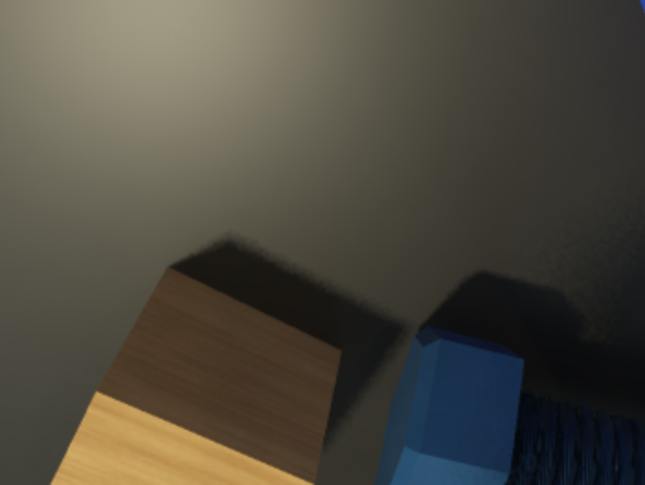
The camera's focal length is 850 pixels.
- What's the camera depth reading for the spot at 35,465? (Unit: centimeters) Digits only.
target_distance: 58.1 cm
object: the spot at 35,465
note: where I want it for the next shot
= 17.3
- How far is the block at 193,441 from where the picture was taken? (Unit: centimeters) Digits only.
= 12
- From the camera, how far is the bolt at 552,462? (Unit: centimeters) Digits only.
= 12.7
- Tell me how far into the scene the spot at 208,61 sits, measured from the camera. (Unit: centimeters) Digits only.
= 12.7
